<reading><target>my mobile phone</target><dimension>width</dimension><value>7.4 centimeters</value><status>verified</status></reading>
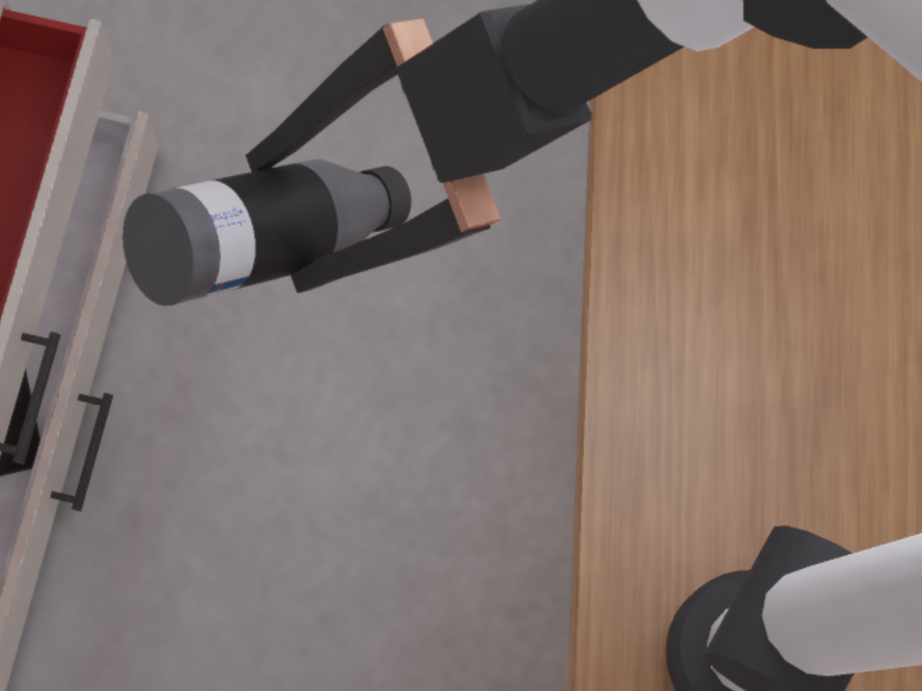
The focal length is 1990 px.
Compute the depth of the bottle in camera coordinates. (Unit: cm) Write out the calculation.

True size ≈ 4.8 cm
Edge pixels: (255, 172), (279, 276)
Size in pixels = √((279 − 255)² + (276 − 172)²) = 107 px
Distance from the camera = focal length × true size / size in pixels = 1990 × 4.8 / 107 = 89.3 cm
